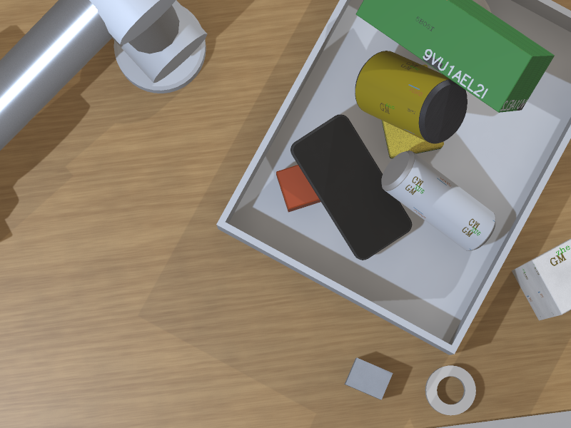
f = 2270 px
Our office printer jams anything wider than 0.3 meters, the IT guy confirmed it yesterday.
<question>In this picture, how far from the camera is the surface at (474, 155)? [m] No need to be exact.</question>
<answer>around 2.6 meters</answer>
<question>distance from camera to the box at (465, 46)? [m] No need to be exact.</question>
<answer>around 2.4 meters</answer>
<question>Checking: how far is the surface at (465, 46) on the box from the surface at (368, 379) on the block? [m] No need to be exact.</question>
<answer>around 0.4 meters</answer>
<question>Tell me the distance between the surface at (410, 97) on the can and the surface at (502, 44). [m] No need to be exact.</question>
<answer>around 0.1 meters</answer>
